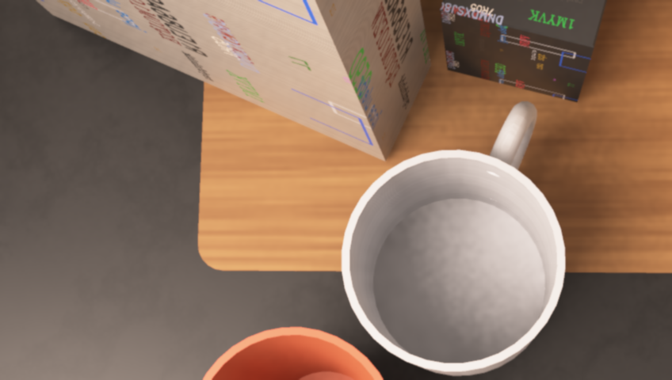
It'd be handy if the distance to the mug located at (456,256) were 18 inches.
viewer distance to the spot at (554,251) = 18 inches
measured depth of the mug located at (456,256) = 22 inches
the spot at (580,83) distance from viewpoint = 21 inches
